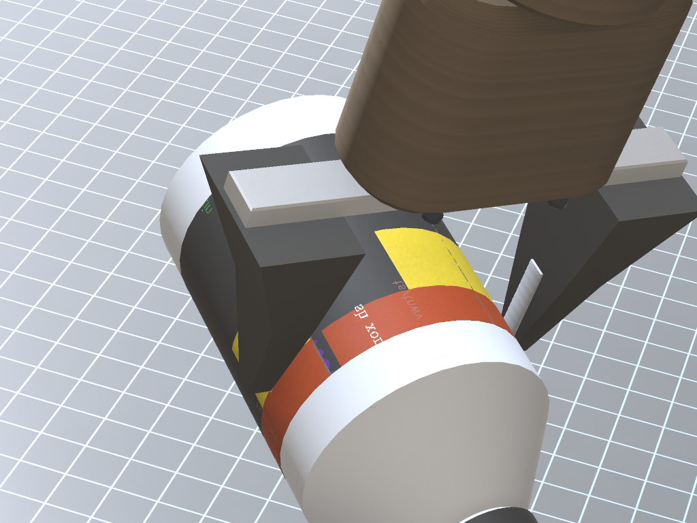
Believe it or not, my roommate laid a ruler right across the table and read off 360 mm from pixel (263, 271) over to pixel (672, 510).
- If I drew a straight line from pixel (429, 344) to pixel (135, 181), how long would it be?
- about 437 mm
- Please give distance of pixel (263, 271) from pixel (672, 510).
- 360 mm
